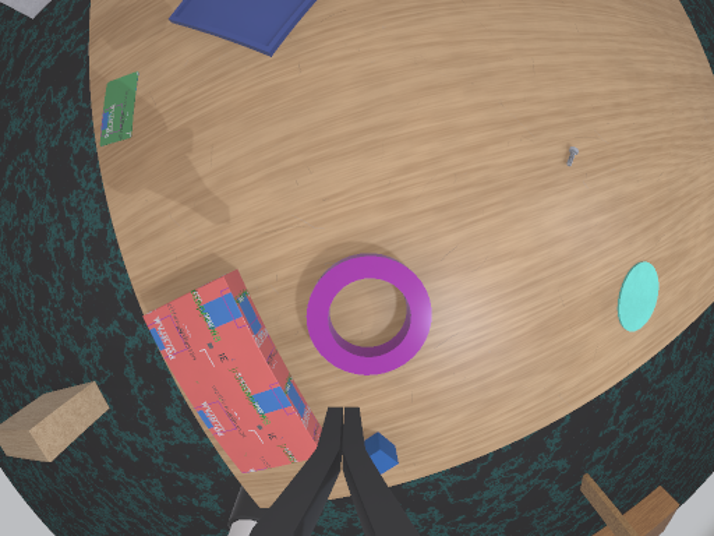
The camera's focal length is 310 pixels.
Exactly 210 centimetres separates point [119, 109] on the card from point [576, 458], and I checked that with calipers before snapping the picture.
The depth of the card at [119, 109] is 25.9 centimetres.
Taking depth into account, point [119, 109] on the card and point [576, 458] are 210 centimetres apart.
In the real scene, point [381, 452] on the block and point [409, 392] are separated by 7.3 centimetres, point to point.
